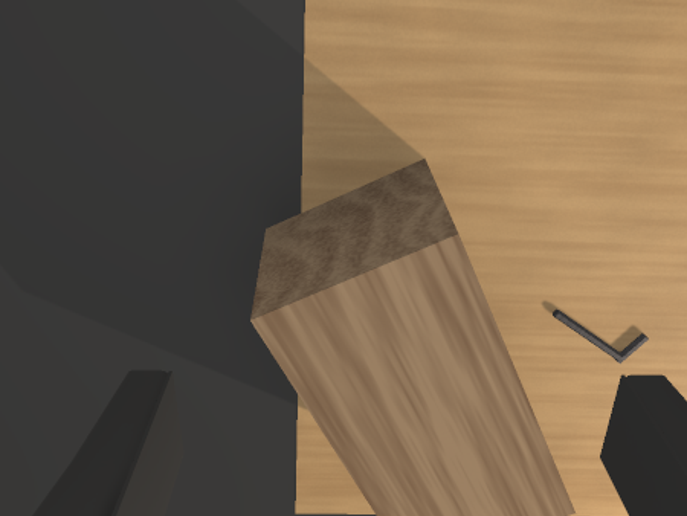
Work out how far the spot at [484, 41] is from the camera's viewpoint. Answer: 18.9 cm
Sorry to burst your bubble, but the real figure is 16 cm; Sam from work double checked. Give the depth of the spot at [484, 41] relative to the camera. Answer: 16 cm
